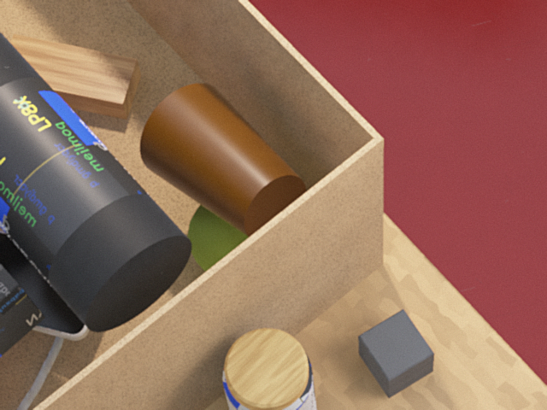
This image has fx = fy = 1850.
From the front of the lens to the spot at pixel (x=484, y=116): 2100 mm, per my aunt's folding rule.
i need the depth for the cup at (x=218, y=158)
1201 mm
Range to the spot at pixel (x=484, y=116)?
2100 mm
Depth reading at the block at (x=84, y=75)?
1341 mm
